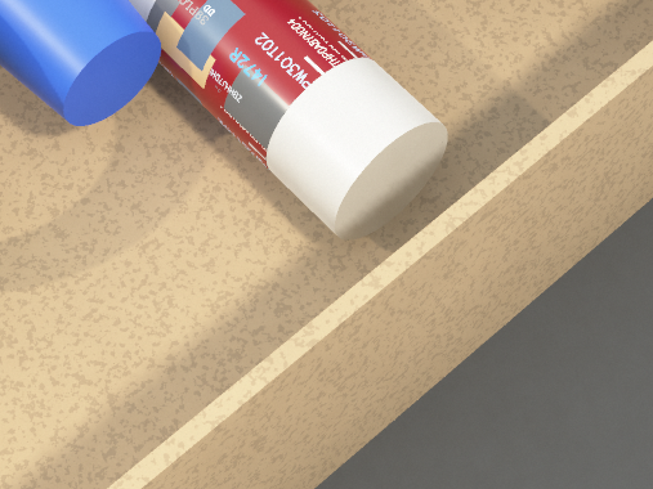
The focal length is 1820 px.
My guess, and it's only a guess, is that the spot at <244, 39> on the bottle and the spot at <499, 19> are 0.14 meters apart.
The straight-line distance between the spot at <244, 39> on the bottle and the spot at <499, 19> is 0.13 meters.
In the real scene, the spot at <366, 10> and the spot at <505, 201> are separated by 0.19 meters, point to point.
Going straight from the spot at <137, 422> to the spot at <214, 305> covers 0.06 meters.
